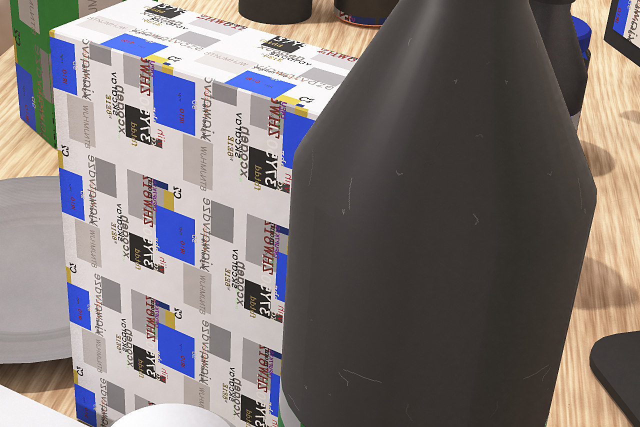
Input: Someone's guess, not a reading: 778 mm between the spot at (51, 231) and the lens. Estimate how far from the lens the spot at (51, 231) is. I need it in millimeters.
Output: The camera is 691 mm from the spot at (51, 231).
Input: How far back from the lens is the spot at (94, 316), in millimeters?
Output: 500 mm or so.
